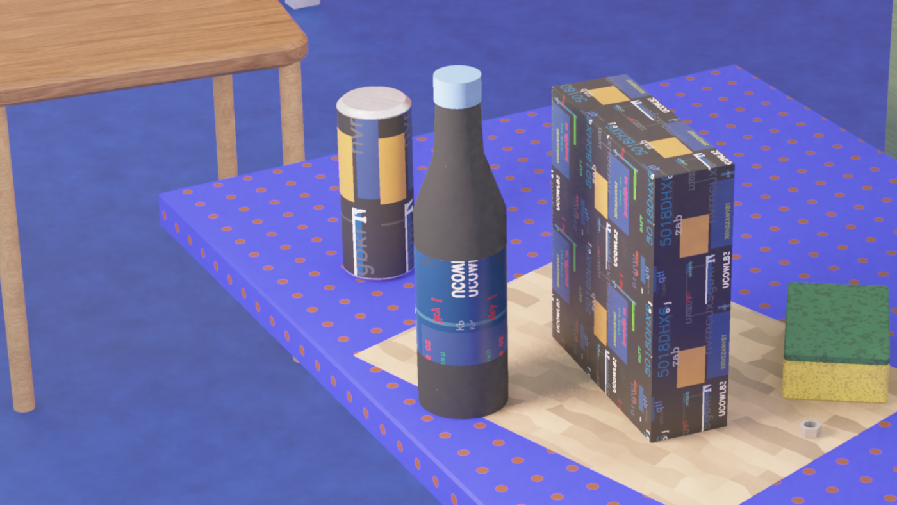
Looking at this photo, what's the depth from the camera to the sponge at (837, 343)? 1.78 m
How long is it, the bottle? 0.24 m
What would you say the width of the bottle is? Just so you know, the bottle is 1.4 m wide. About 0.06 m, going by the photo. Is 1.4 m a typo?
